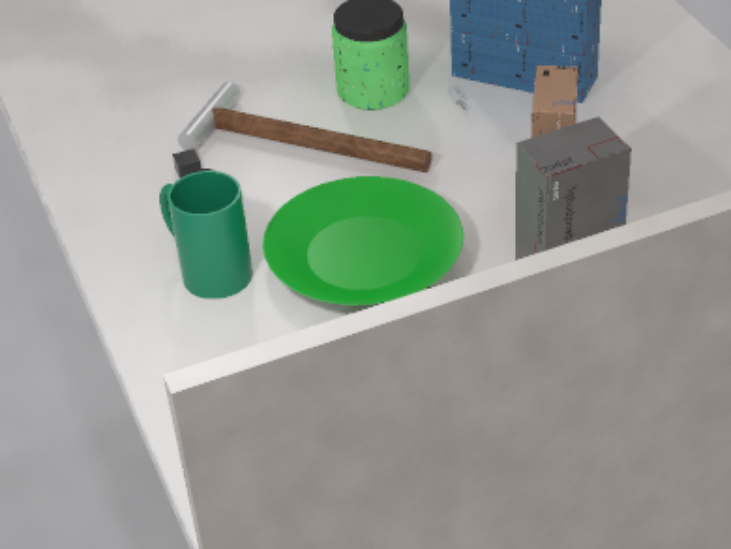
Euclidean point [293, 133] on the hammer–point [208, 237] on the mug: 0.9 ft
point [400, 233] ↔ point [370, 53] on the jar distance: 0.8 ft
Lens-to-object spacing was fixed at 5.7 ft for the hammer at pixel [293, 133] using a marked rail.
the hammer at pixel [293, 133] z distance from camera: 5.7 ft
